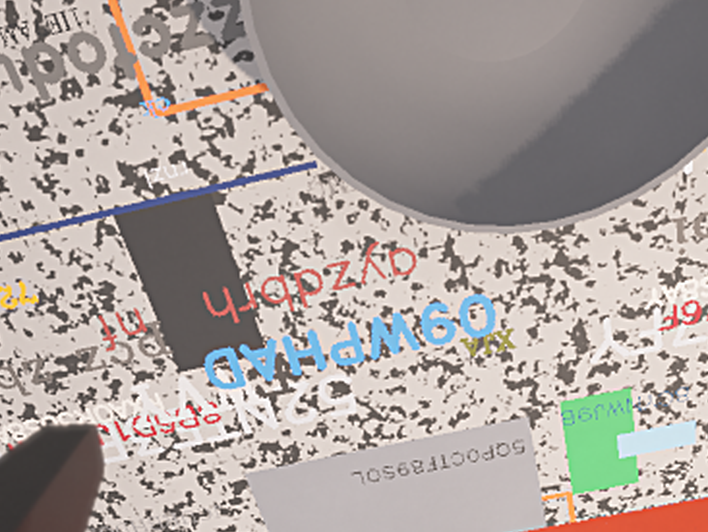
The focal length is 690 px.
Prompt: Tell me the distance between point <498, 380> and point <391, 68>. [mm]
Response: approx. 161mm

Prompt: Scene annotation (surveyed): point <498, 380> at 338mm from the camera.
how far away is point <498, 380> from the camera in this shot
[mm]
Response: 338mm

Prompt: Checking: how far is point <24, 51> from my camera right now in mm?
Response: approx. 267mm

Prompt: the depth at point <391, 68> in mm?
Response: approx. 262mm

